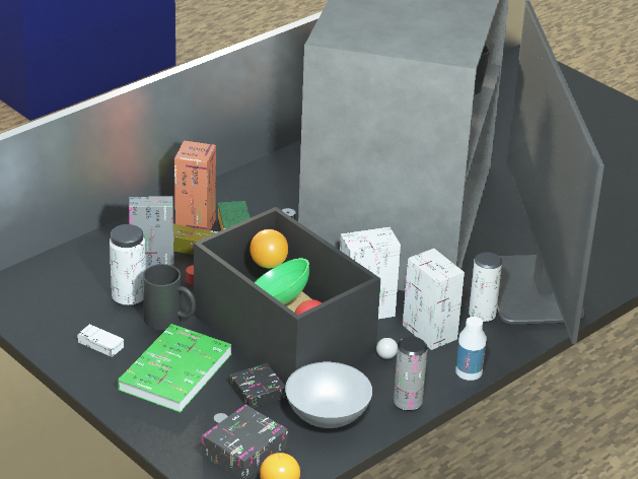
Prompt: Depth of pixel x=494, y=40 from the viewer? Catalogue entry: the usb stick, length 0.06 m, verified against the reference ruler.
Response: 3.52 m

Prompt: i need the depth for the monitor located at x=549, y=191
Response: 3.15 m

